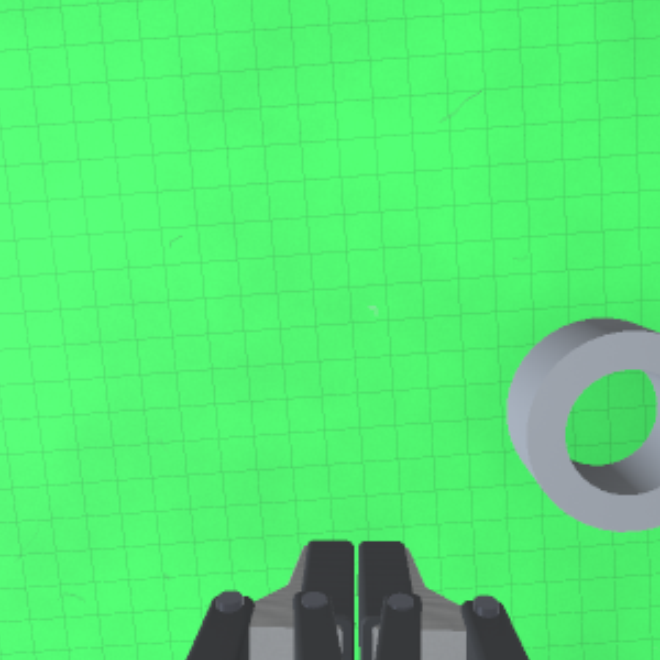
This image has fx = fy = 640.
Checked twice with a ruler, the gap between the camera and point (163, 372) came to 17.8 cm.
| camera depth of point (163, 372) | 17.8 cm |
